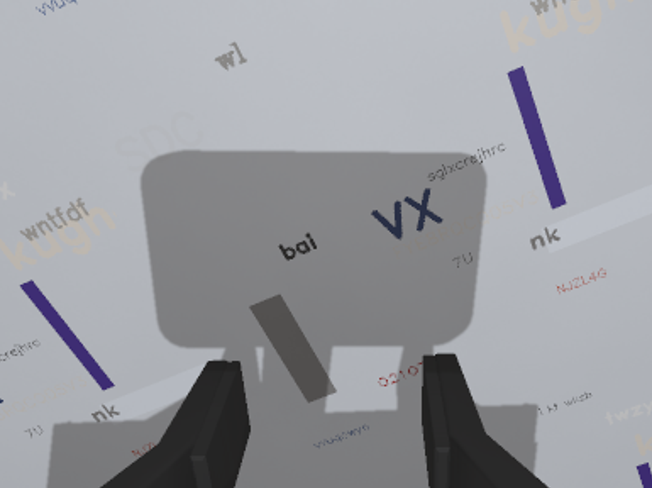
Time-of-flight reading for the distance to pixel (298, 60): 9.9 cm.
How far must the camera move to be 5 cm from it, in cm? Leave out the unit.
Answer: 4.9
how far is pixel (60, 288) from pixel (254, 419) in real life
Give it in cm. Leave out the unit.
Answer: 5.3
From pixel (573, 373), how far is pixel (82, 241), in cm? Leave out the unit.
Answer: 11.4
